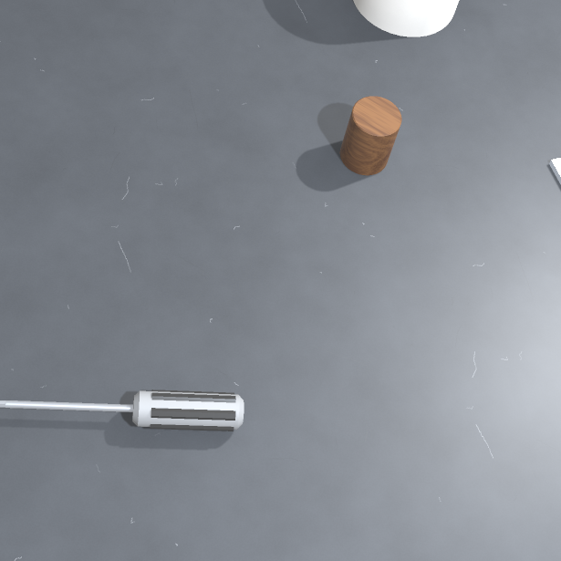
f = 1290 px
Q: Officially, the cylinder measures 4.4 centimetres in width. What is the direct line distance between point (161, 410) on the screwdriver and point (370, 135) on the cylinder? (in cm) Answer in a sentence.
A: I get 31.1 centimetres.
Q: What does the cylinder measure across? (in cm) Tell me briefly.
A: 4.4 centimetres
